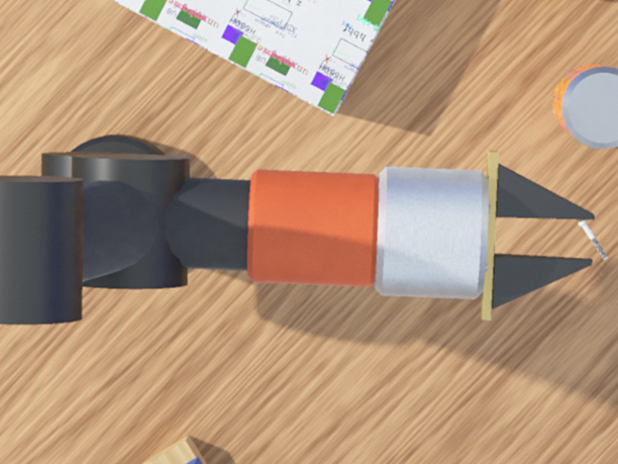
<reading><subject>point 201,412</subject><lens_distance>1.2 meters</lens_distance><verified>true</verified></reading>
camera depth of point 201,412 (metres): 1.2
